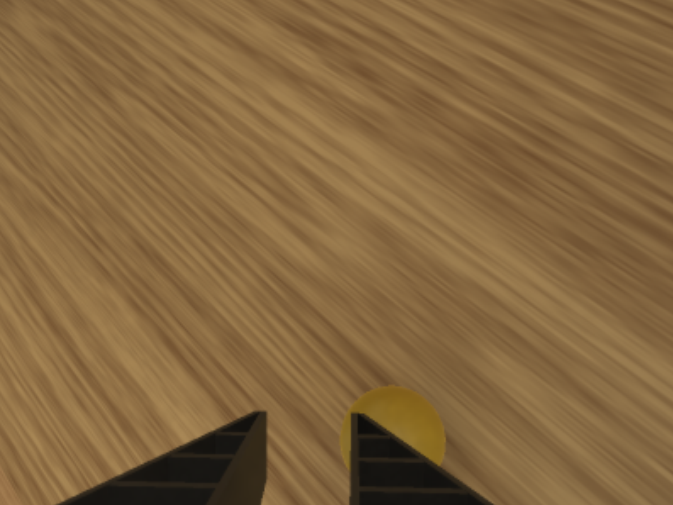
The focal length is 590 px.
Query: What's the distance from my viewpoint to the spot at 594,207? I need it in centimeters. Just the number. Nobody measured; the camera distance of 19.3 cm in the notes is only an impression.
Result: 16.9
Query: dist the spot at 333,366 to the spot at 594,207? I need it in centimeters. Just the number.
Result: 10.1
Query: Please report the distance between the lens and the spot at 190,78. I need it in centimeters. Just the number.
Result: 25.8
